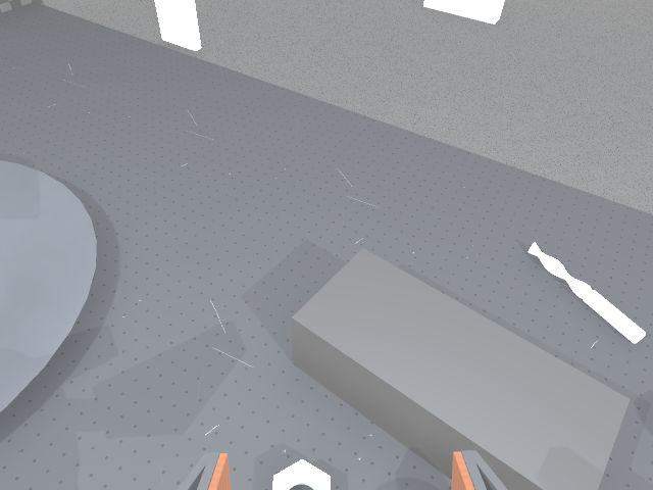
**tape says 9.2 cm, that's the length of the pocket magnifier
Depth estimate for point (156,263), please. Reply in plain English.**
Looks like 32.6 cm.

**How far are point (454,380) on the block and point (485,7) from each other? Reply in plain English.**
Roughly 275.3 cm in a straight line.

